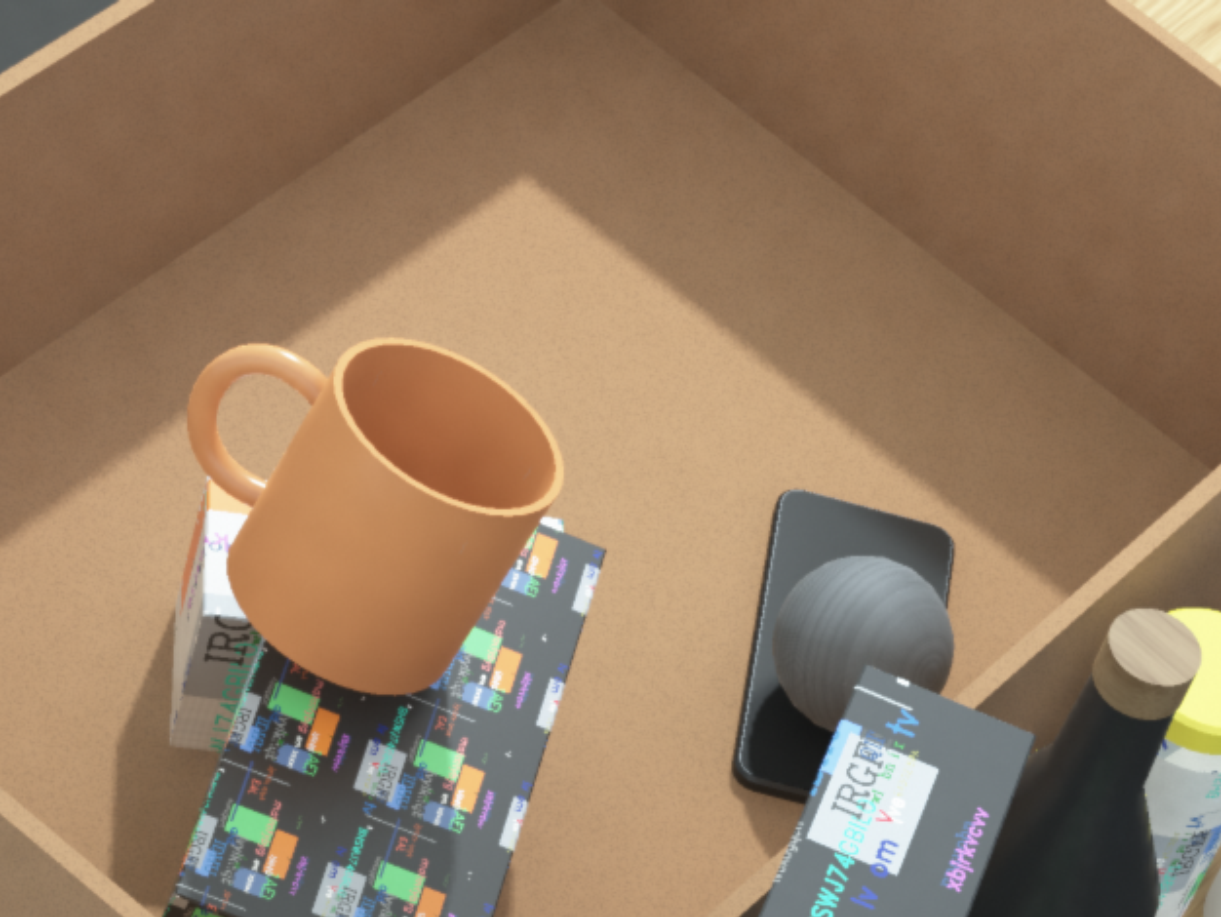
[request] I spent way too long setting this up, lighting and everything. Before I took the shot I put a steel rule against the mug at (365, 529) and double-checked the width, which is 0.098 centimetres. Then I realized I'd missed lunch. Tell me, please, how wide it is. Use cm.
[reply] I think there's been a mix-up: it looks like 12 centimetres, not 0.098 centimetres.
